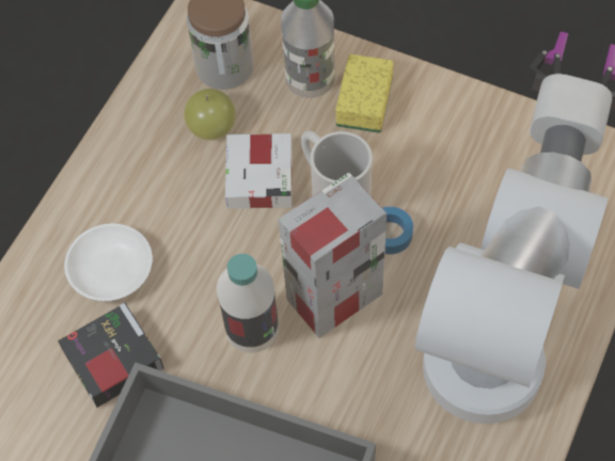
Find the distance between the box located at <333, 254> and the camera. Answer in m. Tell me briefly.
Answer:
Around 1.21 m.
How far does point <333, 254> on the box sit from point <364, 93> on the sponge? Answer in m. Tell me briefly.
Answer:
~0.321 m
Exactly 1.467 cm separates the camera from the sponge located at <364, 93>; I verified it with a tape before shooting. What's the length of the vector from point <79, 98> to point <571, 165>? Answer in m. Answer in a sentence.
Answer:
That's roughly 1.5 m.
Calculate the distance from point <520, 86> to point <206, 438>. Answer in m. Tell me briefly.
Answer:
About 1.443 m, straight-line.
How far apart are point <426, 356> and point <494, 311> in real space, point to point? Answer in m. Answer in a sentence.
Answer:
They're about 0.264 m apart.
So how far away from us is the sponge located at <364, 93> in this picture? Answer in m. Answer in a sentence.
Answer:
1.467 cm can't be right. It looks like about 1.467 m.
